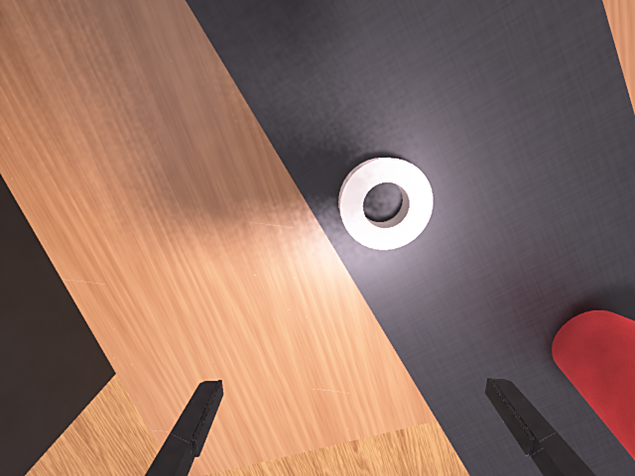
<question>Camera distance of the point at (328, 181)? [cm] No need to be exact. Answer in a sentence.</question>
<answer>The camera is separated from the point at (328, 181) by 23 centimetres.</answer>
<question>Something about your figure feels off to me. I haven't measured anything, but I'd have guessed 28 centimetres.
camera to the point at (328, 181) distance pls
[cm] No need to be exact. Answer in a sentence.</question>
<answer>The point at (328, 181) sits 23 centimetres from the camera.</answer>
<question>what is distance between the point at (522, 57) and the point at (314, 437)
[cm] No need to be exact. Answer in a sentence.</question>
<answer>Measured in 3D, the distance from the point at (522, 57) to the point at (314, 437) is 35 centimetres.</answer>
